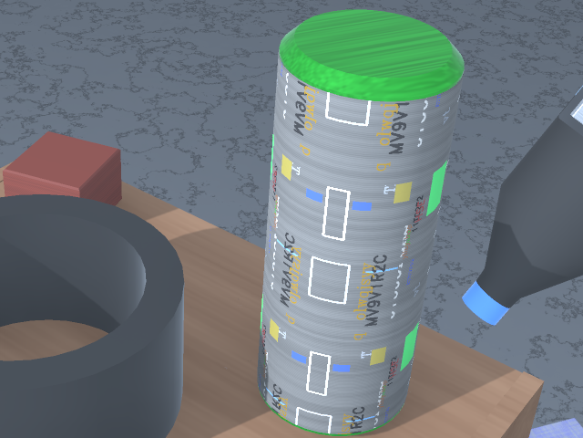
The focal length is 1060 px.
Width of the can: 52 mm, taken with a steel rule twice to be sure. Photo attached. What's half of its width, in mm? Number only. 26
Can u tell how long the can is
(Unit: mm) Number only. 140
